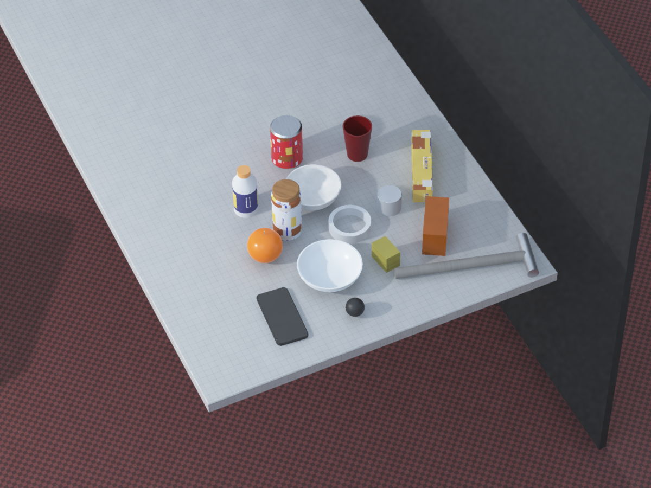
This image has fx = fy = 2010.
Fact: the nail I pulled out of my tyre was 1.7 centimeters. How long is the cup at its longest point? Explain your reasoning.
Distance ≈ 465.4 cm
Edges: (357, 115), (357, 161)
Size in pixels = 161 - 115 = 46 px
True size = distance · size in pixels / focal length = 465.4 · 46 / 2010 = 10.7 cm
